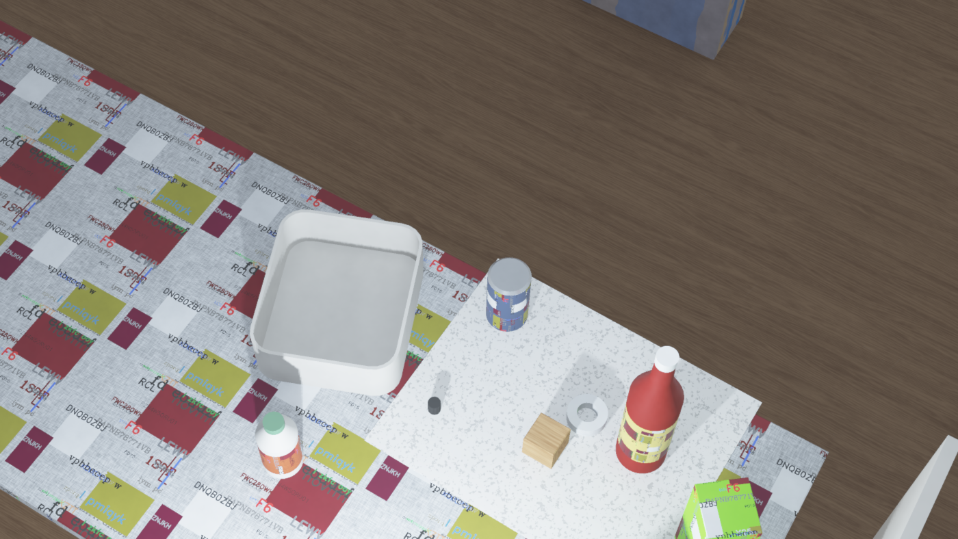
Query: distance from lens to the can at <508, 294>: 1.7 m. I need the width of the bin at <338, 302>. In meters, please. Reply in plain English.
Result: 0.2 m
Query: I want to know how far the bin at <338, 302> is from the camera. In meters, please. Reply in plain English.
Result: 1.8 m from the camera.
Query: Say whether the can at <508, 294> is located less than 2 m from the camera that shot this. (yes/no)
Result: Yes.
